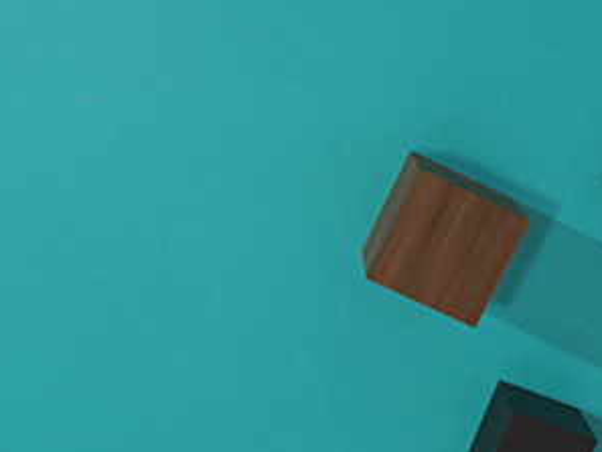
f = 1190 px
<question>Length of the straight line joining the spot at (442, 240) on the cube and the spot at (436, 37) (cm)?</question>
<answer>8cm</answer>
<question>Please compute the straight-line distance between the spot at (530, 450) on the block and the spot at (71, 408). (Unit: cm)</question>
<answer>17.7cm</answer>
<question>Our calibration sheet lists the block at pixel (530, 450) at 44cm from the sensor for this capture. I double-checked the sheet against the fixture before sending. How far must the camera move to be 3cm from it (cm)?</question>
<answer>41cm</answer>
